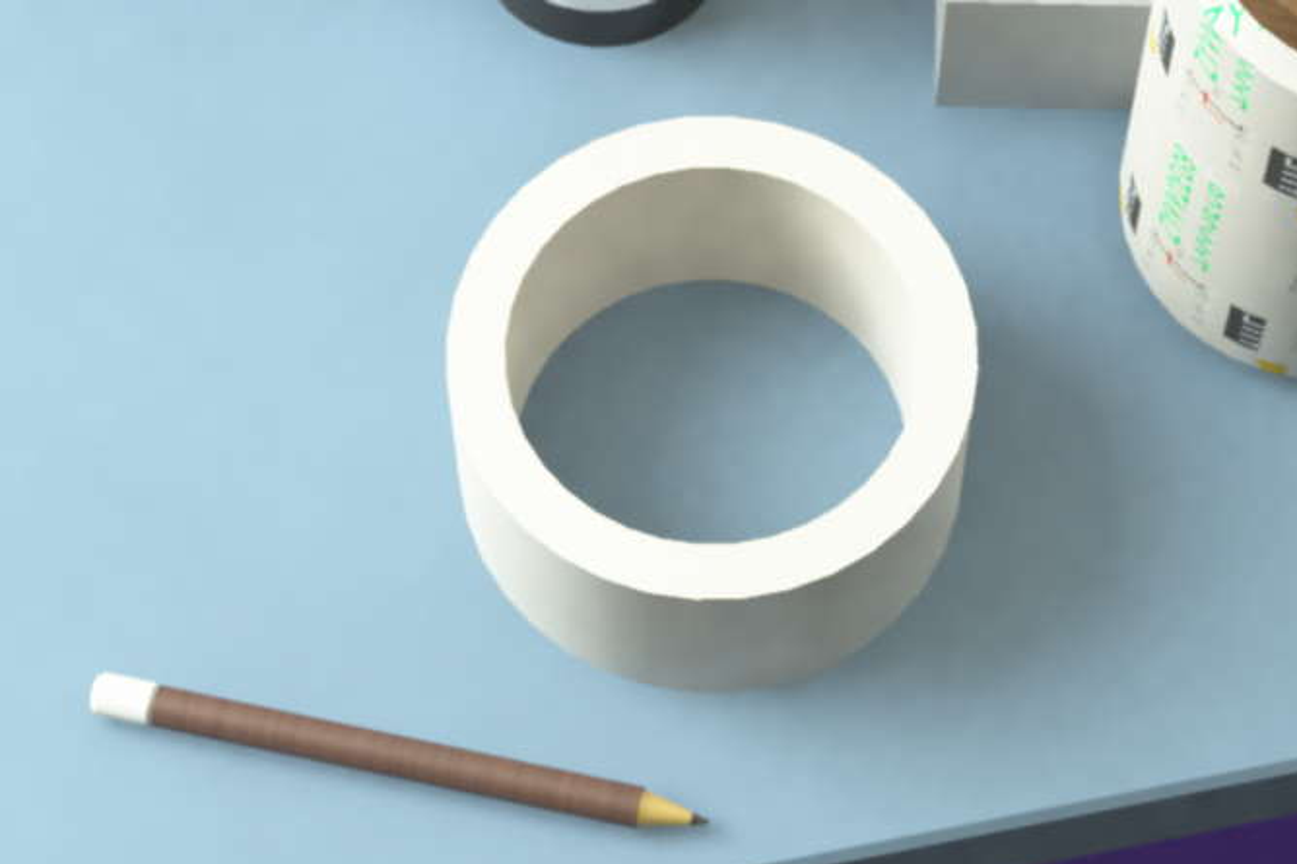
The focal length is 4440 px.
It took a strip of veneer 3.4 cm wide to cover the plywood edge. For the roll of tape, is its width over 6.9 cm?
yes
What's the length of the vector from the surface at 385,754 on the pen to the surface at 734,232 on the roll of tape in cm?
12.1
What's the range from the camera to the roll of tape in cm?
84.8
